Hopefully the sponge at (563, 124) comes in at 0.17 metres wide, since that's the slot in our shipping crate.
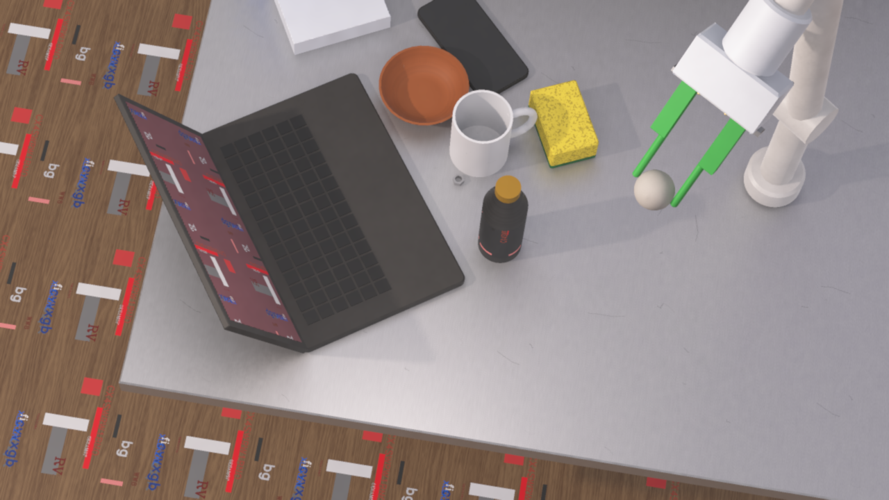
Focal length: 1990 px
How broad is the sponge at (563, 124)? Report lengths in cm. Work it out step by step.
Depth ≈ 247.7 cm
Edge pixels: (538, 132), (588, 115)
Size in the image = sqrt((588 - 538)^2 + (132 - 115)^2) = 53 px
Actual size = depth * size in the image / focal length = 247.7 * 53 / 1990 = 6.6 cm
